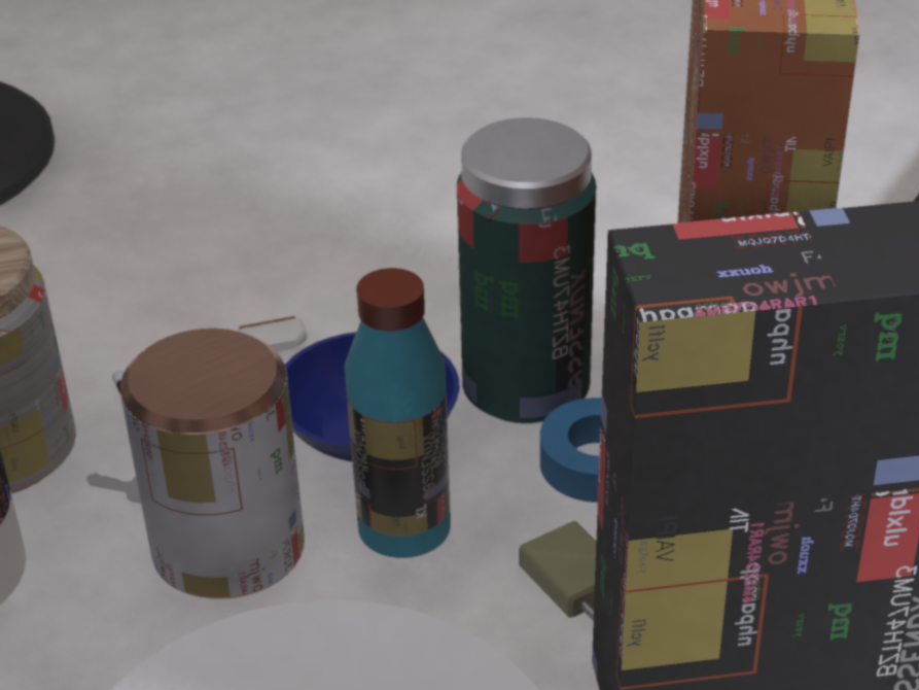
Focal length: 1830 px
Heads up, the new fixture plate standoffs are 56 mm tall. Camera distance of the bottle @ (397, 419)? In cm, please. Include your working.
Real span ≈ 4.5 cm
Edge pixels: (348, 415), (445, 410)
Span in pixels = √((445 - 348)² + (415 - 410)²) = 97 px
Distance from the camera = focal length · real span / span in pixels = 1830 · 4.5 / 97 = 84.9 cm
